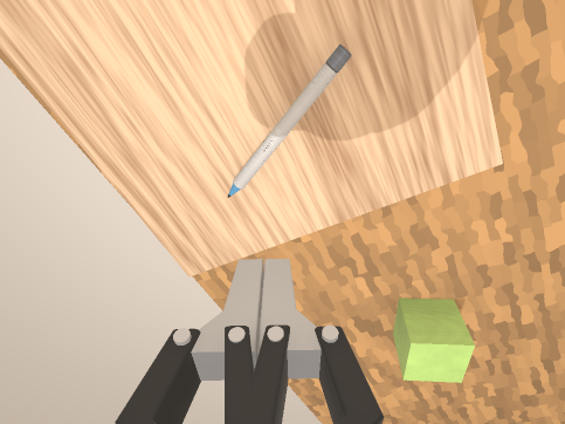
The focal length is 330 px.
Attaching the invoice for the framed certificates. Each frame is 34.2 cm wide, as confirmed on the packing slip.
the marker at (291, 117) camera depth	24 cm
